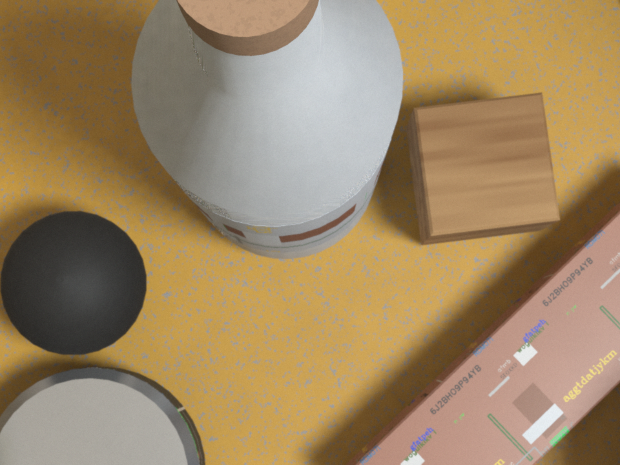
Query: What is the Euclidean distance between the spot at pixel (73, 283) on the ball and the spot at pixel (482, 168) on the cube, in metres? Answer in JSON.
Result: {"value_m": 0.16}
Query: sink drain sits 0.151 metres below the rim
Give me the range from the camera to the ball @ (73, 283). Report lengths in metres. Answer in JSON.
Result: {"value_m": 0.501}
